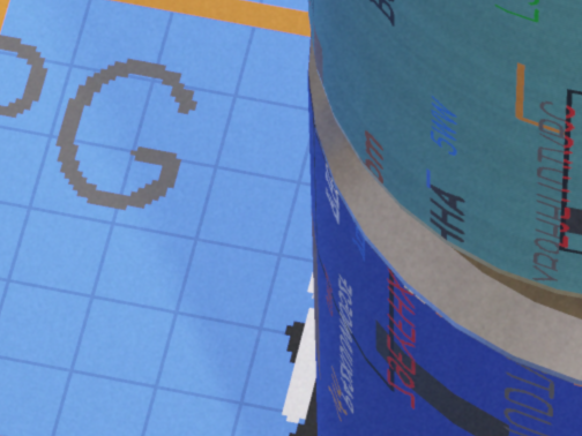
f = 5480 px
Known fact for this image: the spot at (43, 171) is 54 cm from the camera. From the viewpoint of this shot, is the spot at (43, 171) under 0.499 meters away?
nope

